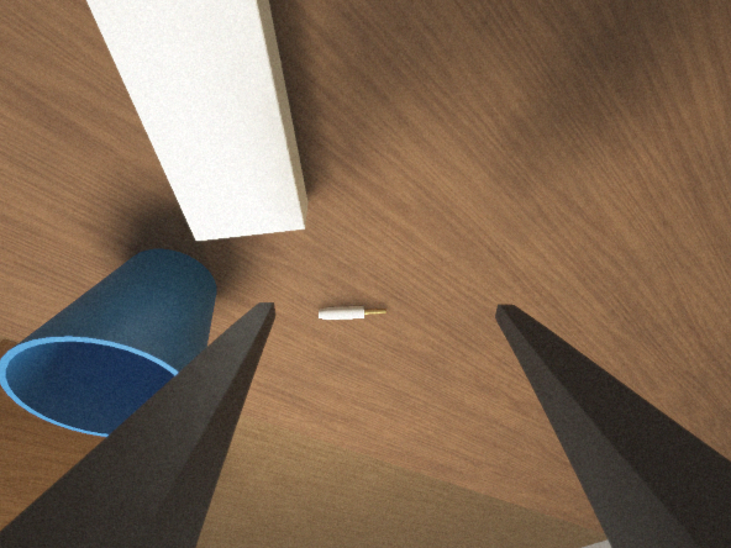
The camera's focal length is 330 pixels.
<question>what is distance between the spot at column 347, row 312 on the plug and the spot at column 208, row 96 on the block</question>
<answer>~16.3 cm</answer>
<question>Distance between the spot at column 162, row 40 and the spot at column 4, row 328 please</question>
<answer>~26.2 cm</answer>
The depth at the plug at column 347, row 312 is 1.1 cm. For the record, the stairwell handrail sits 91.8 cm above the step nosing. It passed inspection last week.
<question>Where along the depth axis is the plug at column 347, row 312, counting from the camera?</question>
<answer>That 1.1 cm doesn't fit this picture. I'd estimate 24.9 cm.</answer>
